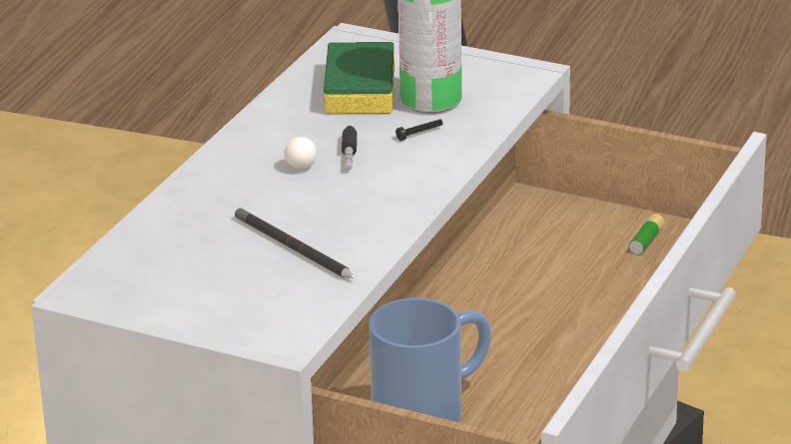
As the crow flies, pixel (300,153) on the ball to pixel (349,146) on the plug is 0.05 metres.
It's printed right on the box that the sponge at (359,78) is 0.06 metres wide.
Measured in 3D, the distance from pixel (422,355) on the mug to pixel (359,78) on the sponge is 0.36 metres.
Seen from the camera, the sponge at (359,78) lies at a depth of 2.15 metres.
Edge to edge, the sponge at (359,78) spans 0.06 metres.
